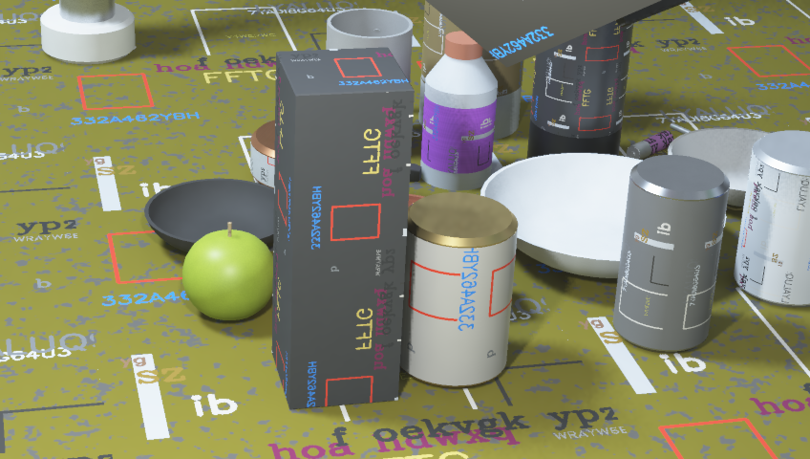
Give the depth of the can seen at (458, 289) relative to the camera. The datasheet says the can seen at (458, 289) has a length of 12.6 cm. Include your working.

Physical size ≈ 12.6 cm (your figure)
Opposite edges: (453, 388), (464, 194)
Size in the image = √((464 − 453)² + (388 − 194)²) = 194 px
Focal length ≈ 1720 px
Distance = focal length × physical size / size in the image = 1720 × 12.6 / 194 = 111.7 cm
